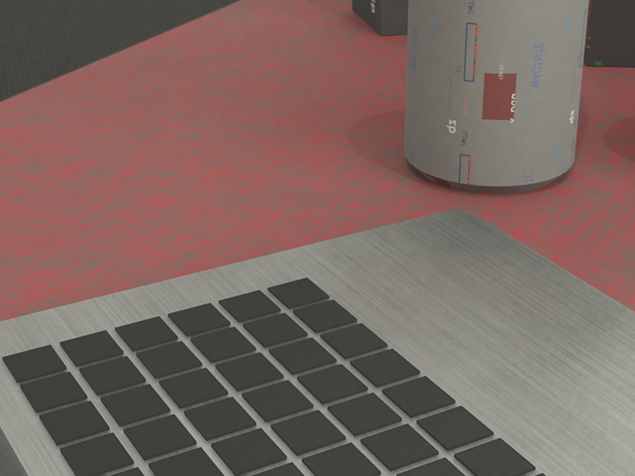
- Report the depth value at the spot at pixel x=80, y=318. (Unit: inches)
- Approximately 16.3 inches.
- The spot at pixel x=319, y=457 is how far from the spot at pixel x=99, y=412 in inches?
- The distance is about 2.7 inches.
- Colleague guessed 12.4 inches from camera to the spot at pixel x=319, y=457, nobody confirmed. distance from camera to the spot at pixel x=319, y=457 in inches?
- Estimated at 13.4 inches.
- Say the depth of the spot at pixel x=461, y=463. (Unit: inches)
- Around 13.4 inches.
